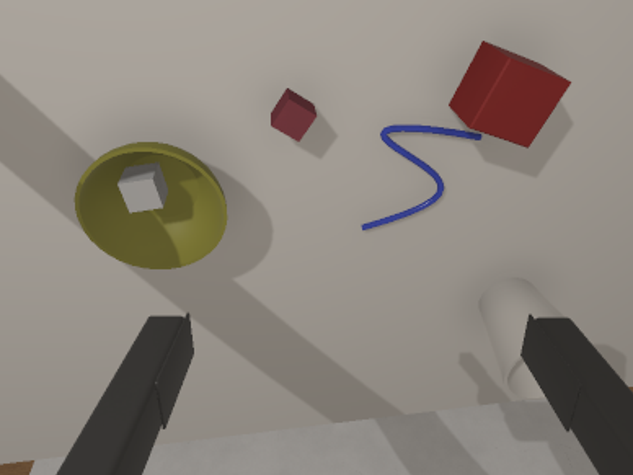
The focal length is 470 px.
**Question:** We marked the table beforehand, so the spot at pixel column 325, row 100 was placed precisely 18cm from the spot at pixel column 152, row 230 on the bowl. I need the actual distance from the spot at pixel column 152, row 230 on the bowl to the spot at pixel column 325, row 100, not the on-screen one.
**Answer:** 18cm

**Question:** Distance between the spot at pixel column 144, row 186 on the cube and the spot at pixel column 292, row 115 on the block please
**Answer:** ~12.3cm

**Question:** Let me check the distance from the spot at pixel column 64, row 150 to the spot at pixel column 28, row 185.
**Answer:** ~4.6cm

